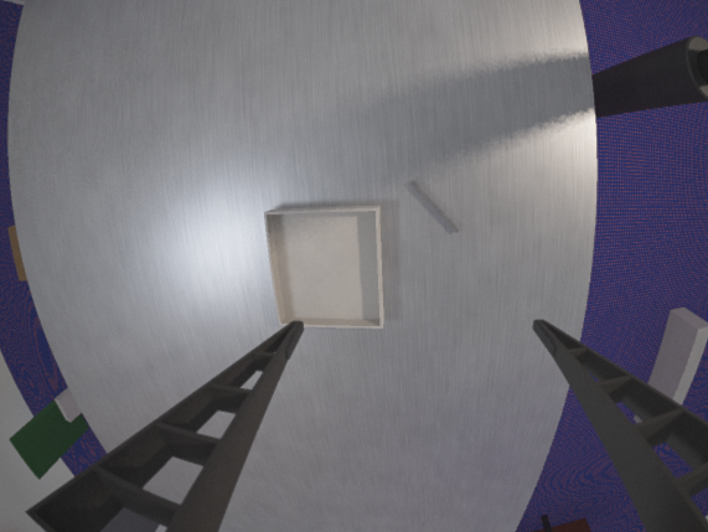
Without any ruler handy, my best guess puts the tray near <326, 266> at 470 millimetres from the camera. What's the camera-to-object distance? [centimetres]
34.3 cm
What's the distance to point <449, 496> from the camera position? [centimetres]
44.8 cm
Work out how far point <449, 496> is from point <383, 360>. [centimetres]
32 cm
